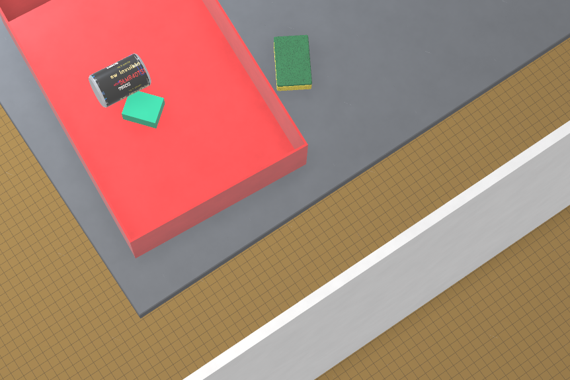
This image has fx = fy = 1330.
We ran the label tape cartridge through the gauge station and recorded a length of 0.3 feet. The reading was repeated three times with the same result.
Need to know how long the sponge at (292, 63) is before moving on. 0.4 feet
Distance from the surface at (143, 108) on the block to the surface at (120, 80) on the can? 0.3 feet
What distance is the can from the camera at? 8.8 feet
